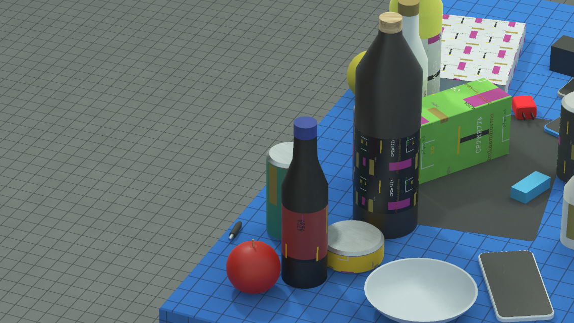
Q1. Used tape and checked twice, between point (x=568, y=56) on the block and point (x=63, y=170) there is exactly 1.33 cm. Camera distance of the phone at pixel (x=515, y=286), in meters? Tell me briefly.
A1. Roughly 2.88m.

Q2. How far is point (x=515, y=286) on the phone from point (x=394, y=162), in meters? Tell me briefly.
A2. I'd say 0.23m.

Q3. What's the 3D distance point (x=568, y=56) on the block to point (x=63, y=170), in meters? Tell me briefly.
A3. It looks closer to 1.33m, so I'd double-check that 1.33 cm.

